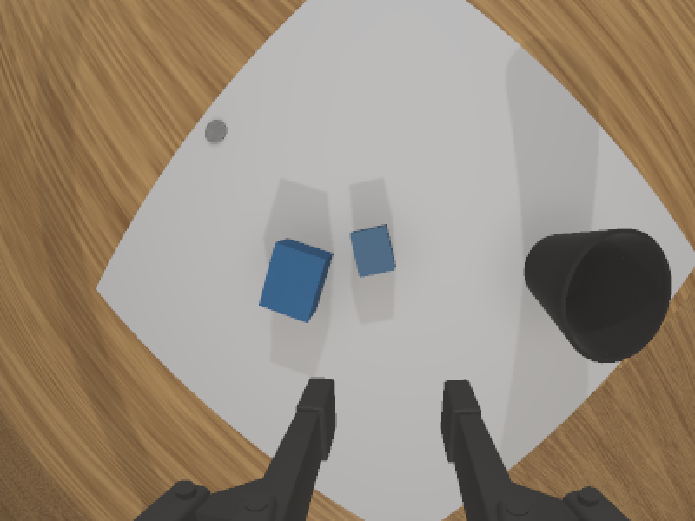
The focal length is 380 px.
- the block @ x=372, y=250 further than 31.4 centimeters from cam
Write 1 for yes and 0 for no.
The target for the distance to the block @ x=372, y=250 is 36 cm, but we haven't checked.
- 0
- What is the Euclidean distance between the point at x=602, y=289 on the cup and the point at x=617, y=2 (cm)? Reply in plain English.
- The distance is about 26.4 centimeters.
